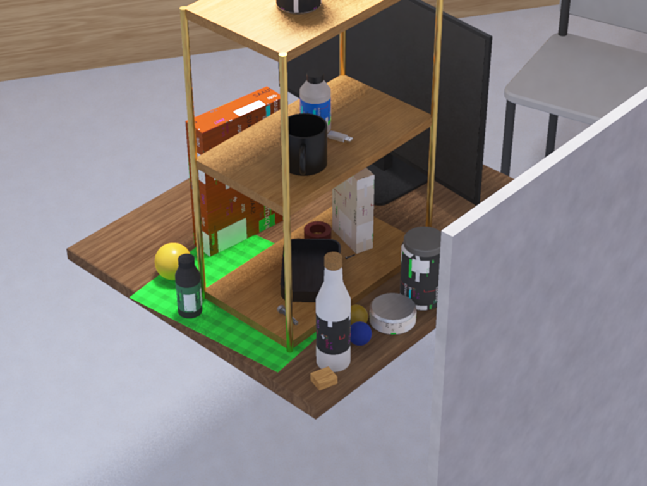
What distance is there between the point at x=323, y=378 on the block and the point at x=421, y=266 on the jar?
approximately 0.28 meters
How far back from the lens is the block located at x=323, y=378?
approximately 2.5 meters
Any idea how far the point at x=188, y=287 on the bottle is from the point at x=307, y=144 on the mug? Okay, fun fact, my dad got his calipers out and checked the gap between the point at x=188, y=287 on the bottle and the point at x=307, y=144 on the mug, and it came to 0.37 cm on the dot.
It looks closer to 0.37 meters, so I'd double-check that 0.37 cm.
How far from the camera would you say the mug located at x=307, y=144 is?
approximately 2.43 meters
